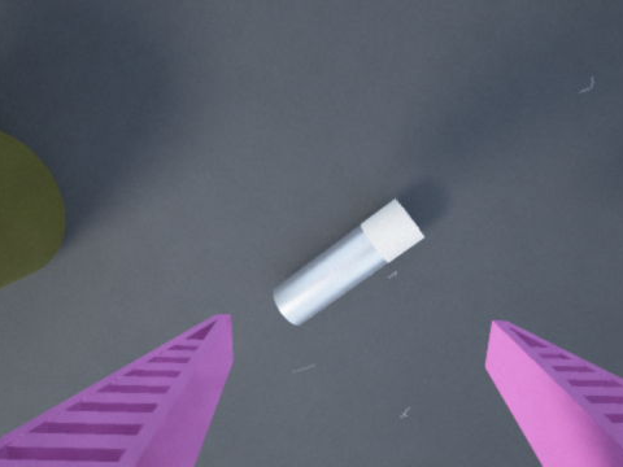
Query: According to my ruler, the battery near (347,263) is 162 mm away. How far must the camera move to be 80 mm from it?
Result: That comes to 82 mm.
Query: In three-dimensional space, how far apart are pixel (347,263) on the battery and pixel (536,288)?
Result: 100 mm
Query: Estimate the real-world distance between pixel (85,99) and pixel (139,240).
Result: It comes to 68 mm.
